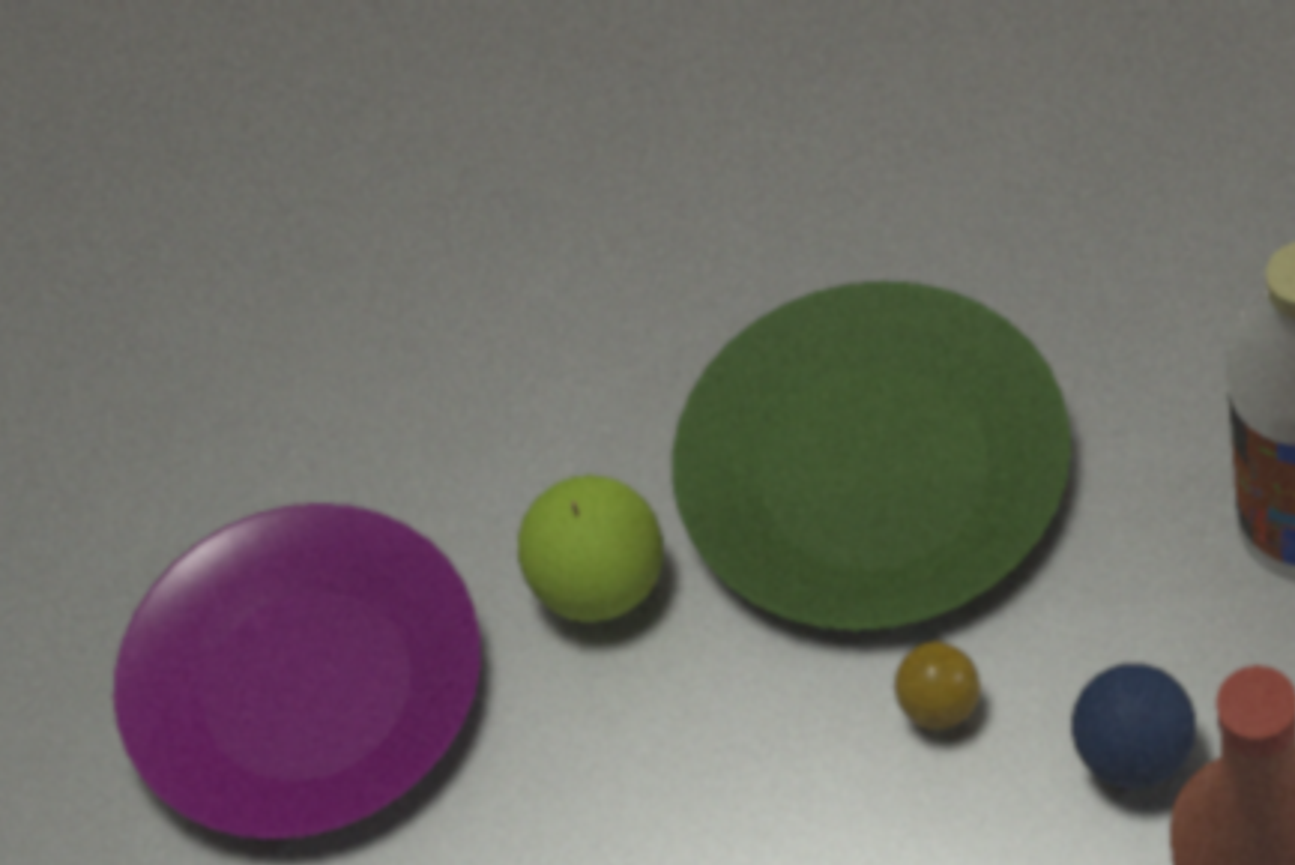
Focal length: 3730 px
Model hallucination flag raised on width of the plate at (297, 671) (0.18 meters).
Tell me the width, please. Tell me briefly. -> Somewhere near 0.17 meters.
